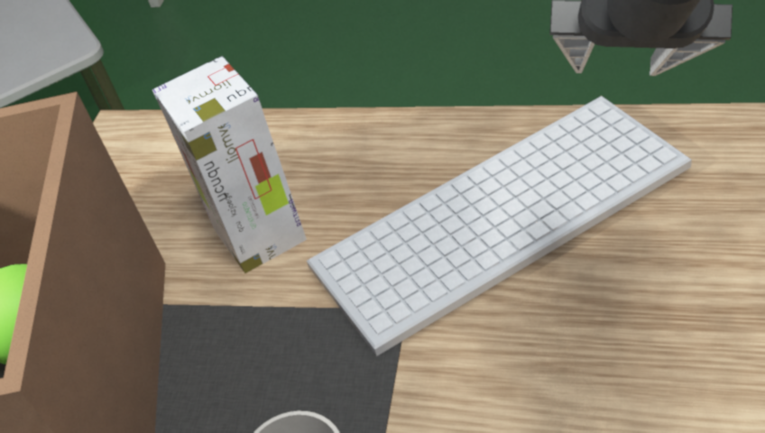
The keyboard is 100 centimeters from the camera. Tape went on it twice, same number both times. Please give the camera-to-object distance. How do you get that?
Distance = 100.0 cm (as stated)
There's nothing to calculate: the depth is 100.0 cm.
